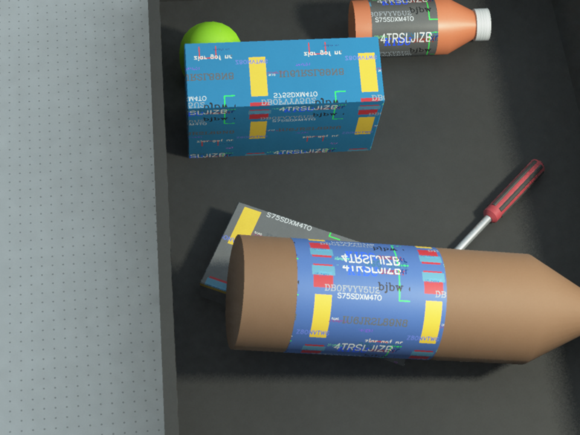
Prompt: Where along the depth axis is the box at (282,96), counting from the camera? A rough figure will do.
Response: 1.18 meters.

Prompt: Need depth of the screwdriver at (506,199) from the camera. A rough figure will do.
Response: 1.24 meters.

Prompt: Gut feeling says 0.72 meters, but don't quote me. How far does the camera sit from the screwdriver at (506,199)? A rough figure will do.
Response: 1.24 meters.

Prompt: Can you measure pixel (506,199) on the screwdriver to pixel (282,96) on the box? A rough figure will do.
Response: 0.22 meters.

